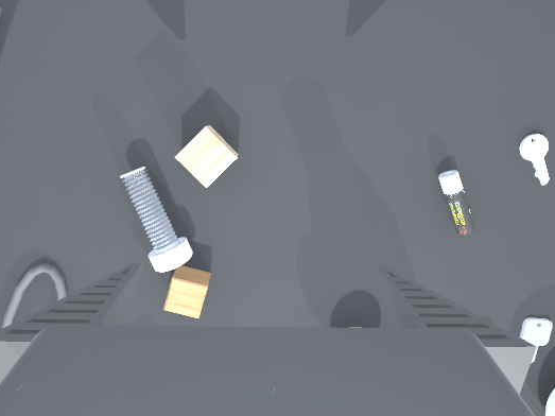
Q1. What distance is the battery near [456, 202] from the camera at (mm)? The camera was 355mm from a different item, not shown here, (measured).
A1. Around 302mm.

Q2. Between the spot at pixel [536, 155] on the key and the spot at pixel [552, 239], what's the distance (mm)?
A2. Around 75mm.

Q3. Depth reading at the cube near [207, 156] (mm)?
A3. Around 262mm.

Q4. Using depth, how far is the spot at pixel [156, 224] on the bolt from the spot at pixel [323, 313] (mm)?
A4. Around 157mm.

